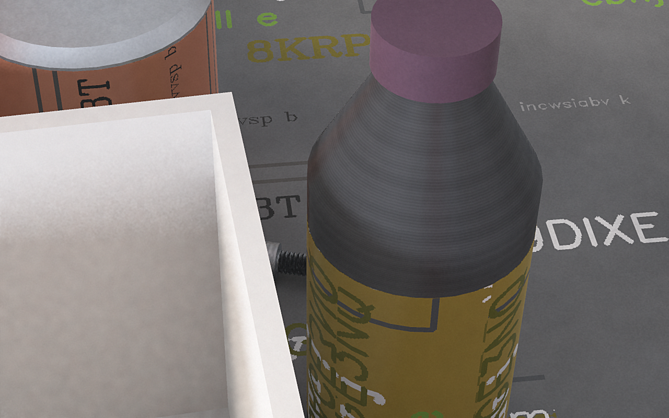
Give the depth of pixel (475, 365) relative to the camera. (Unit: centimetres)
~37 centimetres

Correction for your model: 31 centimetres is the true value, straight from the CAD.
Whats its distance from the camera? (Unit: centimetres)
31 centimetres

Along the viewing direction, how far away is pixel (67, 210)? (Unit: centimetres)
~31 centimetres

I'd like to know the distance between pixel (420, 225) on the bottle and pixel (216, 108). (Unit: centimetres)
~5 centimetres

